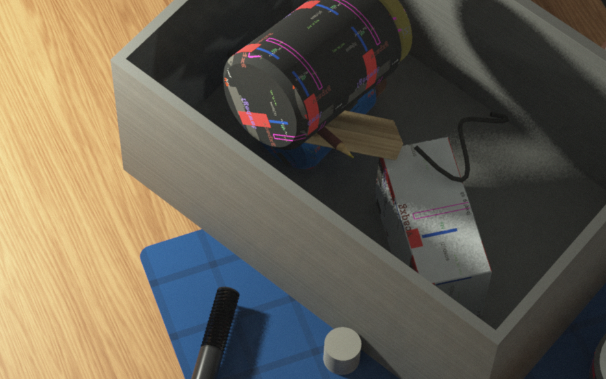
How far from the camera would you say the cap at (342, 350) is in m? ~1.56m
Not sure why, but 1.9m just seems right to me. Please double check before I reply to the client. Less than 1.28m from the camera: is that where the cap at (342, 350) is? No
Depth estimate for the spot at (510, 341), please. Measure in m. ~1.44m
